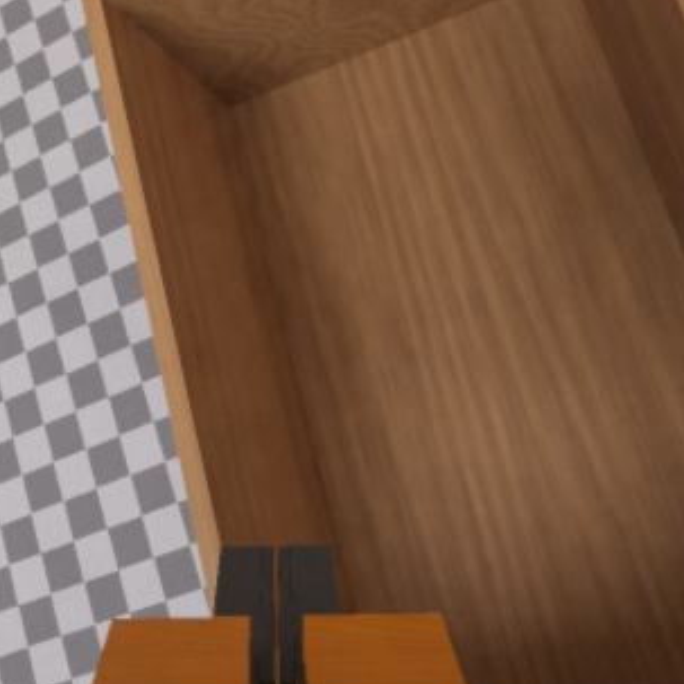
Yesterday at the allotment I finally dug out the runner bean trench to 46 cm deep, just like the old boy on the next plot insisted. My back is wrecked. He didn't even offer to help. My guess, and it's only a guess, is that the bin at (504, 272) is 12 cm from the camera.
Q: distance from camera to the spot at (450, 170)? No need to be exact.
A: 24 cm
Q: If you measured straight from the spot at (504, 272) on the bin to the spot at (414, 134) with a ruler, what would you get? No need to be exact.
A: 5 cm
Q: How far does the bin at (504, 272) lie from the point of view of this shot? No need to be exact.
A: 23 cm
